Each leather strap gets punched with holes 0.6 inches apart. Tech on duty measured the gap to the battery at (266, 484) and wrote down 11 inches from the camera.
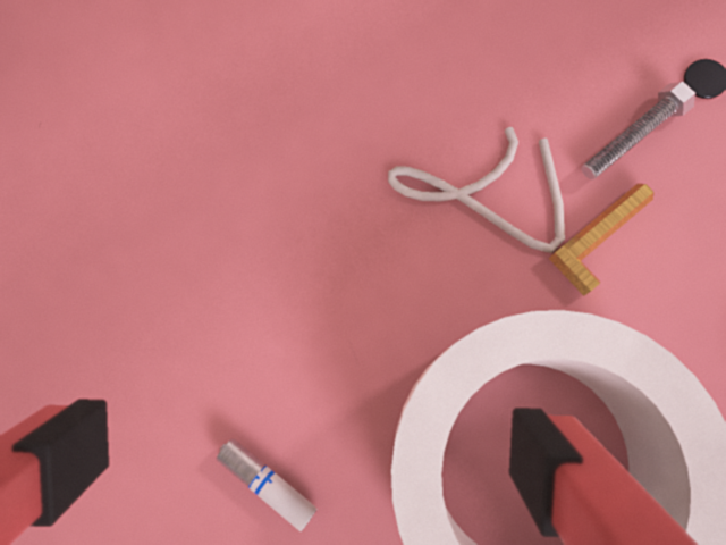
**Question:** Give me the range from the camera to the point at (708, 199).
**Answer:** Approx. 12 inches

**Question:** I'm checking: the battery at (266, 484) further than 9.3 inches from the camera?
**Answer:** Yep

